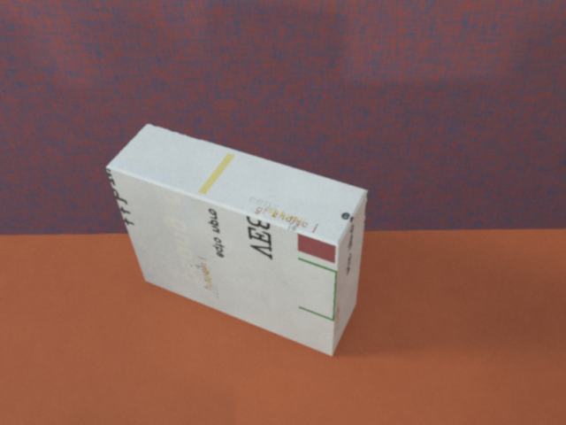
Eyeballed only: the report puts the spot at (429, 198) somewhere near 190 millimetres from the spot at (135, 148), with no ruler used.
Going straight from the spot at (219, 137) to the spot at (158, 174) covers 370 millimetres.
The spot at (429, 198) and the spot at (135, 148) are 463 millimetres apart.
